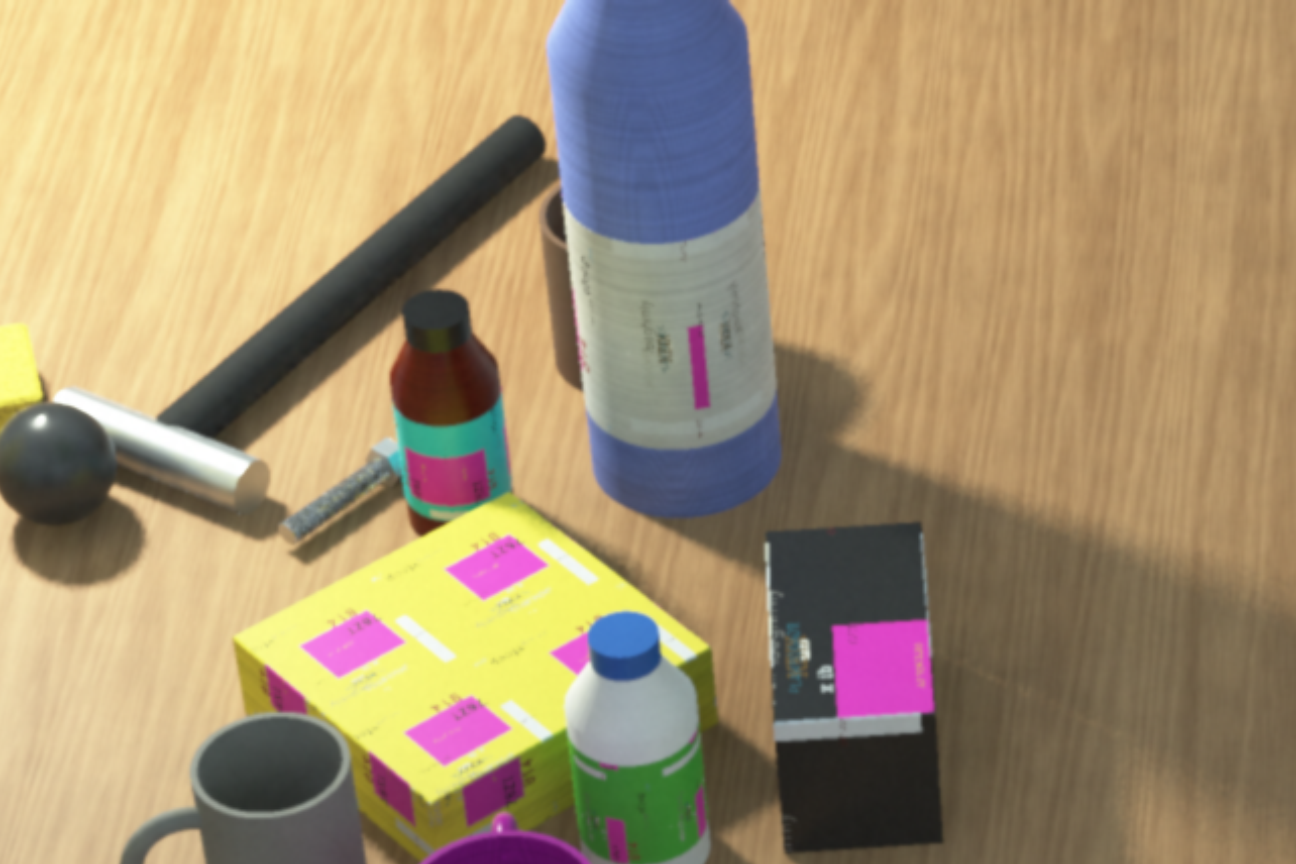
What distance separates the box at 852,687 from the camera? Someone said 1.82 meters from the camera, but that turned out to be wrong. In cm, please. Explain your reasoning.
Real size ≈ 14.5 cm
Edge pixels: (842, 528), (862, 847)
Size in pixels = sqrt((862 - 842)^2 + (847 - 528)^2) = 320 px
Focal length ≈ 5490 px
Distance = focal length * real size / size in pixels = 5490 * 14.5 / 320 = 248.8 cm
